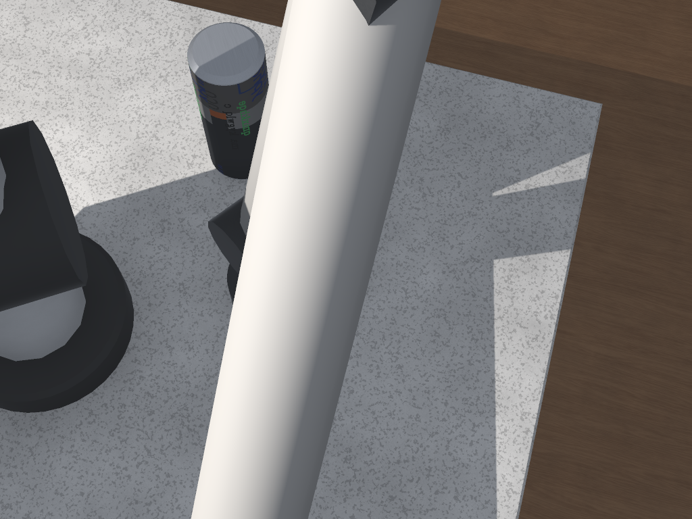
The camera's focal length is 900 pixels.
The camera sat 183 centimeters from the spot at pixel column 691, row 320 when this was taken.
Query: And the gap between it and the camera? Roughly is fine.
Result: Depth: 183 centimeters.
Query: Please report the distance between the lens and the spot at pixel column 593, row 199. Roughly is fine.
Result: The depth is 195 centimeters.
